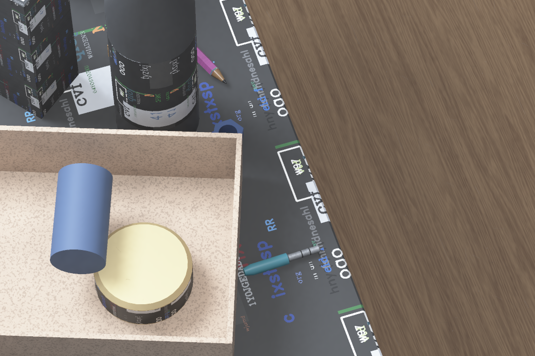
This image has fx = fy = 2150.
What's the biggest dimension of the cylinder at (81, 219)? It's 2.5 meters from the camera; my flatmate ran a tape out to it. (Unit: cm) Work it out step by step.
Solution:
Distance ≈ 250.0 cm, as given
Endpoints: (76, 273), (86, 163)
Apparent size = √((86 − 76)² + (273 − 163)²) = 110 px
Actual size = distance × apparent size ÷ focal length = 250.0 × 110 ÷ 2150 = 12.8 cm
